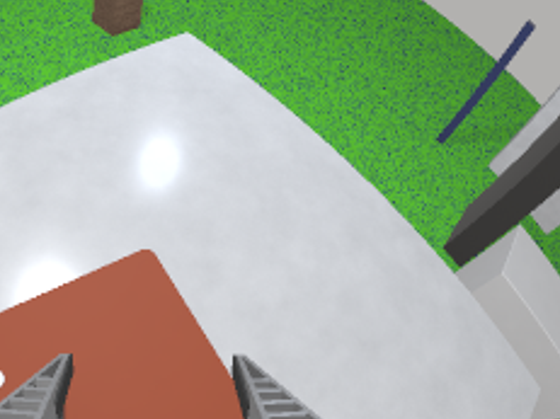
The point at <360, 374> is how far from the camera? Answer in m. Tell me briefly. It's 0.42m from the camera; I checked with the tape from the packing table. The depth of the point at <360, 374> is 0.42 m.
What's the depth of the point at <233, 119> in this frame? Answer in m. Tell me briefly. The depth of the point at <233, 119> is 0.555 m.
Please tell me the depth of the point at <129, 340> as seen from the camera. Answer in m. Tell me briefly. The distance between the lens and the point at <129, 340> is 0.346 m.
